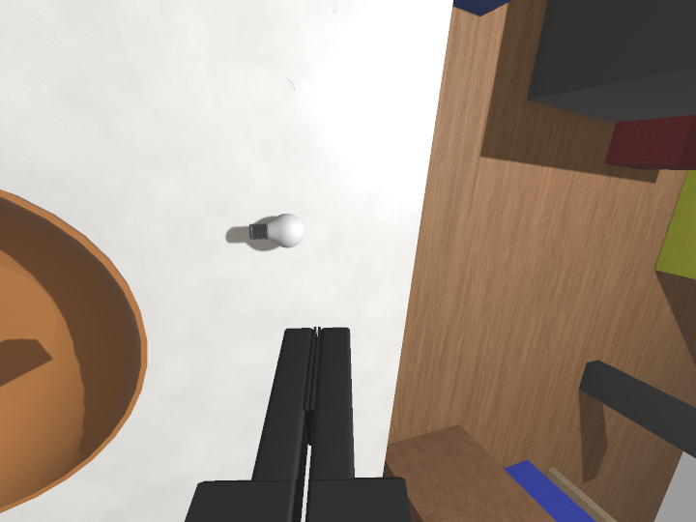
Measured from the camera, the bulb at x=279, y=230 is 237 mm away.
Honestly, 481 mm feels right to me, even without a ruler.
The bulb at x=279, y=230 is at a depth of 237 mm.
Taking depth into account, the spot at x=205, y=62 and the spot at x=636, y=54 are 1342 mm apart.
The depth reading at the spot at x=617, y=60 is 1047 mm.
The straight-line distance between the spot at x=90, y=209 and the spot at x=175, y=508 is 262 mm.
